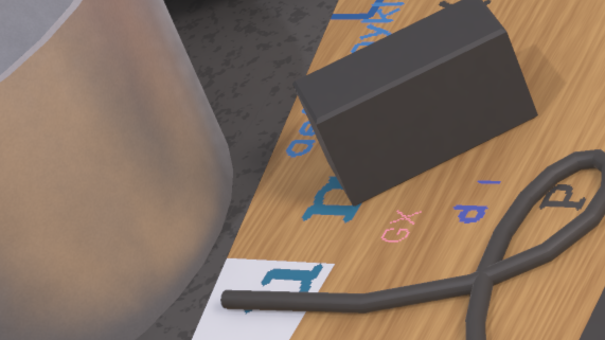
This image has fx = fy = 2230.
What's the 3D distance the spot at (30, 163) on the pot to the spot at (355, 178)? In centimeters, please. about 10 centimeters
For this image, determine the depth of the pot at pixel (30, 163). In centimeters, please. about 60 centimeters
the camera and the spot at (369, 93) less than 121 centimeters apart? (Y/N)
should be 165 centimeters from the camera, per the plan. Y
